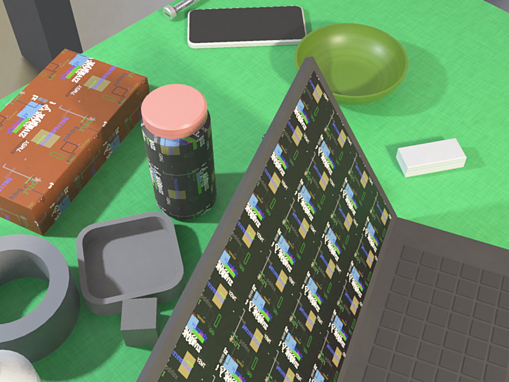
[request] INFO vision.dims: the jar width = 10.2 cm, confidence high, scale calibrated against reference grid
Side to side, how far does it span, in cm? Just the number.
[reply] 10.2
